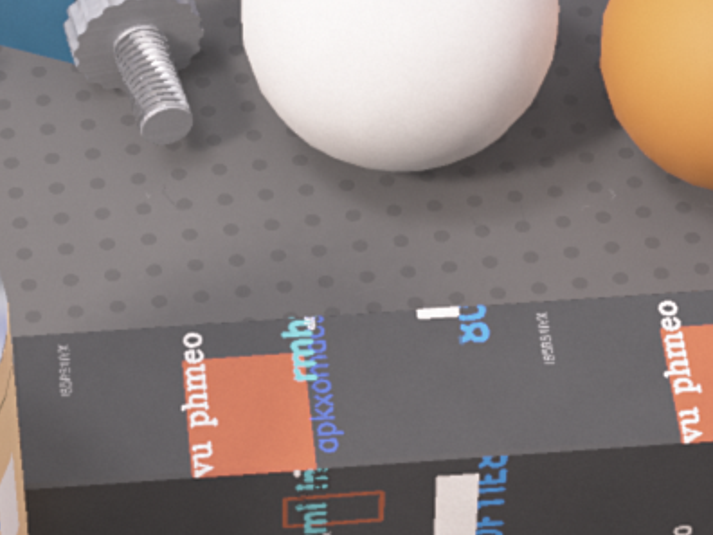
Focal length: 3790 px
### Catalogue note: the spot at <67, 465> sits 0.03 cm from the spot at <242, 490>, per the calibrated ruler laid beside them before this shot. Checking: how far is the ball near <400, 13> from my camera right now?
0.76 m

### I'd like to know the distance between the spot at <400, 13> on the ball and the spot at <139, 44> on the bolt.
0.07 m

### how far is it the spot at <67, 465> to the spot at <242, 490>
That 0.03 cm doesn't fit this picture. I'd estimate 0.03 m.

